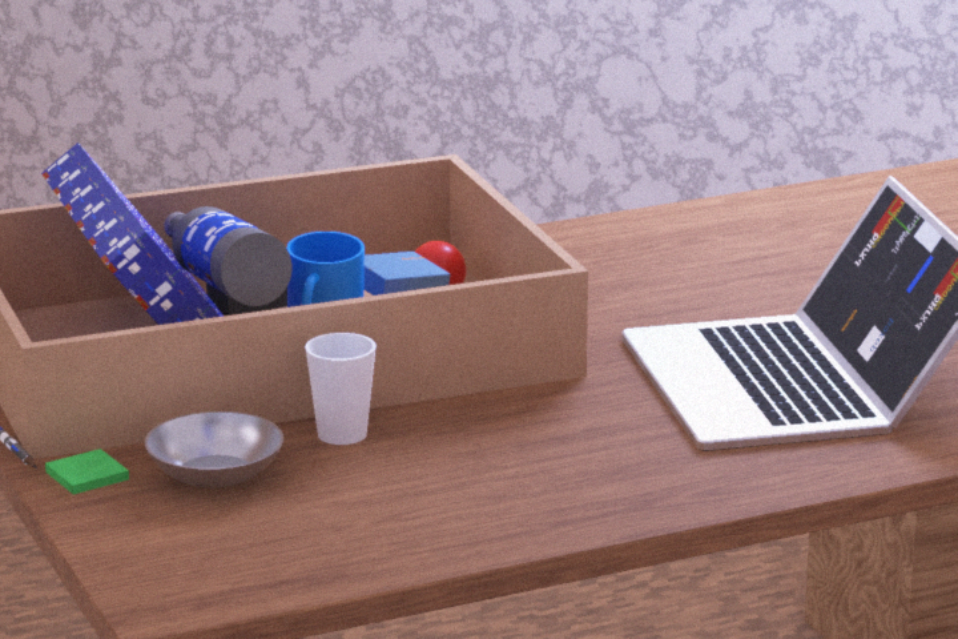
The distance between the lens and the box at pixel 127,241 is 2.86 meters.
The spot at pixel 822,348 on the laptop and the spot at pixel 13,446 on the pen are 0.87 meters apart.
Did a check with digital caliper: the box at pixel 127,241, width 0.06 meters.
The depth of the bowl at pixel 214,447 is 2.86 meters.
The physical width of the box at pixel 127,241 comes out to 0.06 meters.
